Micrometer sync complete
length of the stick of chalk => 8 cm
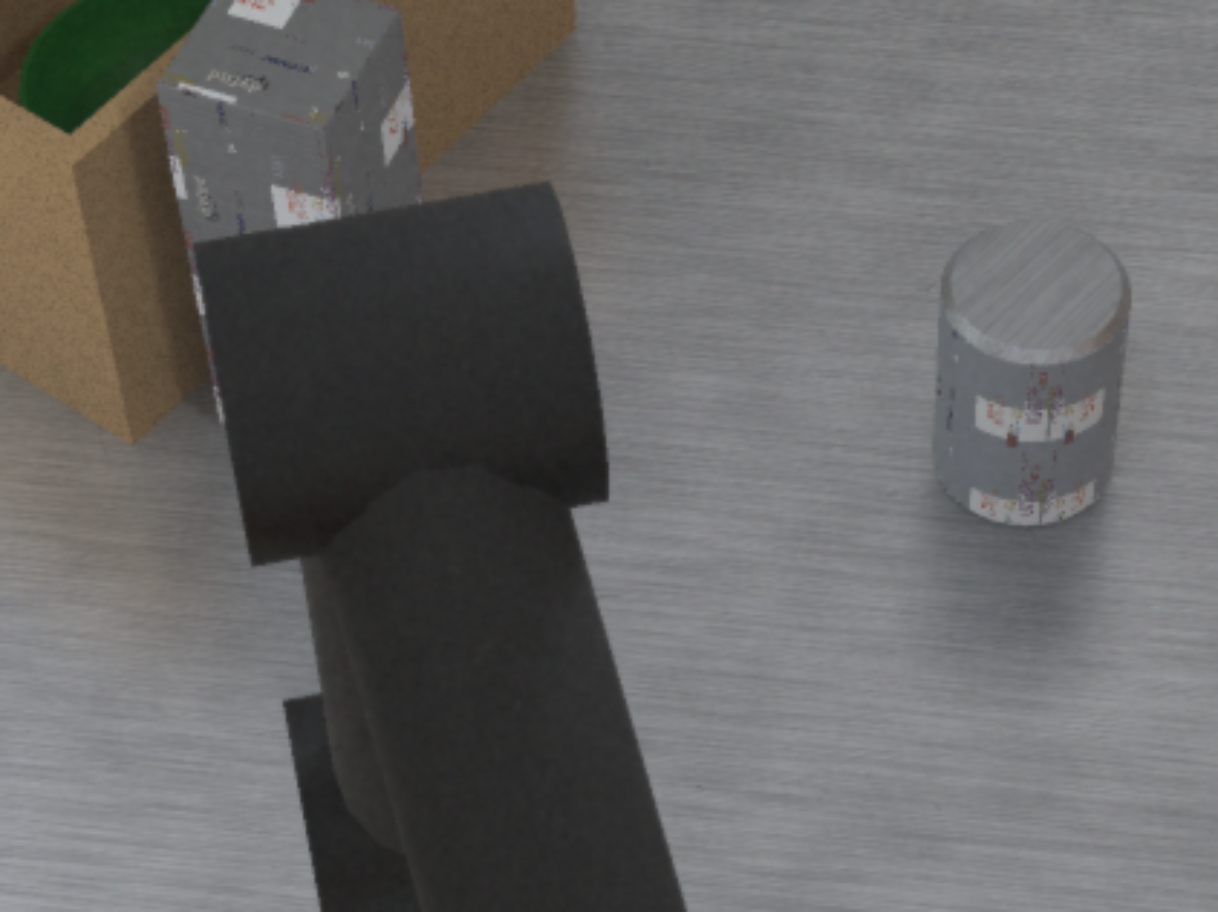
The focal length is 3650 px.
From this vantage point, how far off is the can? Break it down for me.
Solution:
Actual span ≈ 12.4 cm
Opposite edges: (1023, 524), (1038, 224)
Span in the image = √((1038 − 1023)² + (524 − 224)²) = 300 px
Distance = focal length × actual span ÷ span in the image = 3650 × 12.4 ÷ 300 = 150.9 cm
